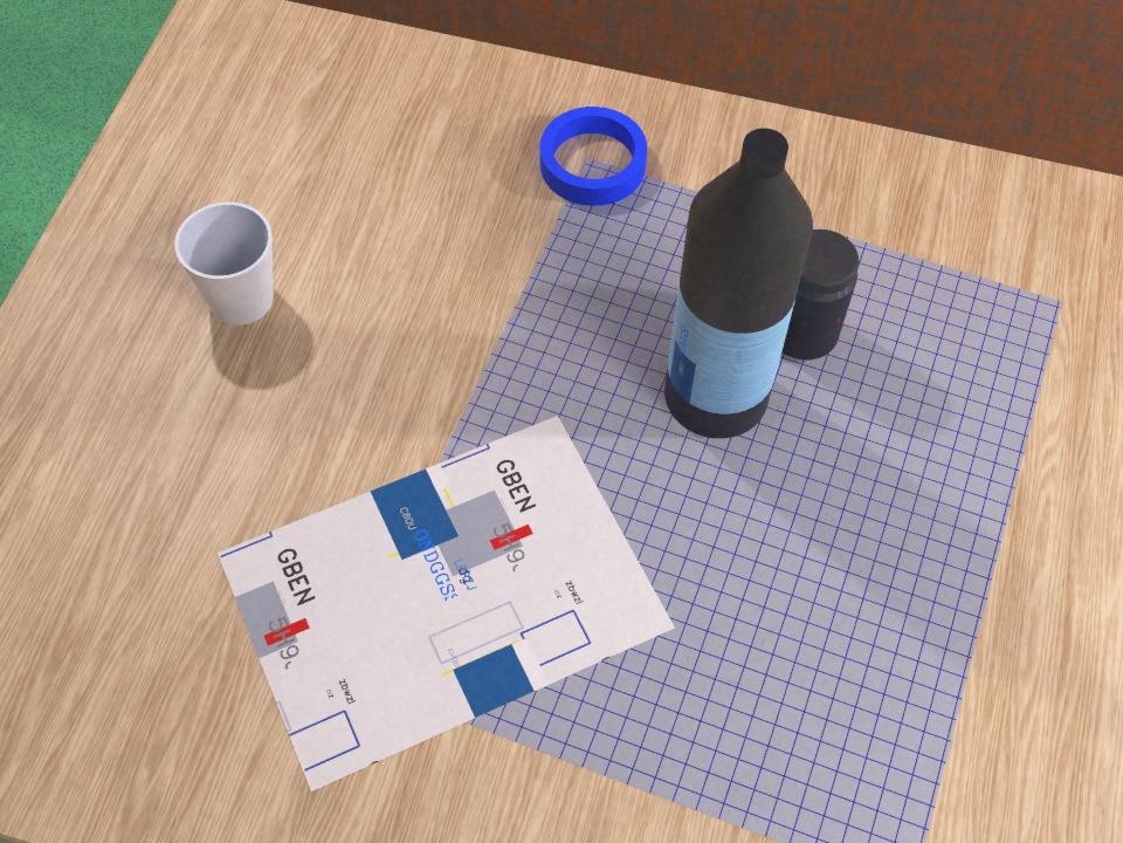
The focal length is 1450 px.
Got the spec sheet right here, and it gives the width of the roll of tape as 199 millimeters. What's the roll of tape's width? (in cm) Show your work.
Real size = 19.9 cm (from the question)
No estimate is needed, so the answer is 19.9 cm.
